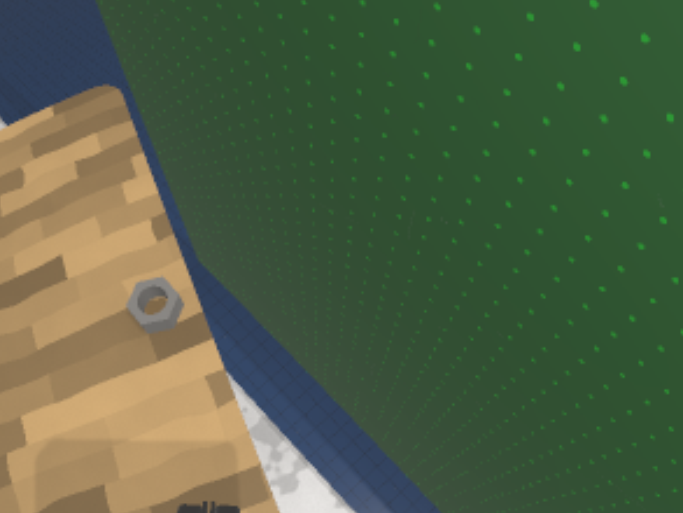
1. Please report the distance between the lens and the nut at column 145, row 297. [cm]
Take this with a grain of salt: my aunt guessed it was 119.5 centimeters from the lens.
about 22.3 centimeters
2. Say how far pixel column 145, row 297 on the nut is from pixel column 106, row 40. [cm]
about 170.6 centimeters
